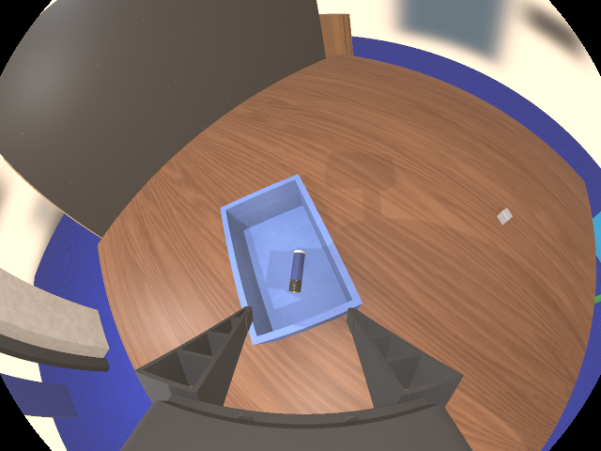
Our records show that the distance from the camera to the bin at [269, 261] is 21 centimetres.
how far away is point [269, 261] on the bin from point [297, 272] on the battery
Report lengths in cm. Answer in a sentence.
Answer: A string stretched from point [297, 272] on the battery to point [269, 261] on the bin would measure 3.7 centimetres.
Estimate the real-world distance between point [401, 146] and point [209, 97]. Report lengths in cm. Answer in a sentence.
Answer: In the real scene, point [401, 146] and point [209, 97] are separated by 41.7 centimetres, point to point.
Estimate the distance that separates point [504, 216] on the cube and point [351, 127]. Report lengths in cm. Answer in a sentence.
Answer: Measured in 3D, the distance from point [504, 216] on the cube to point [351, 127] is 25.4 centimetres.
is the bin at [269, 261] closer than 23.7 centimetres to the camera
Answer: Yes.
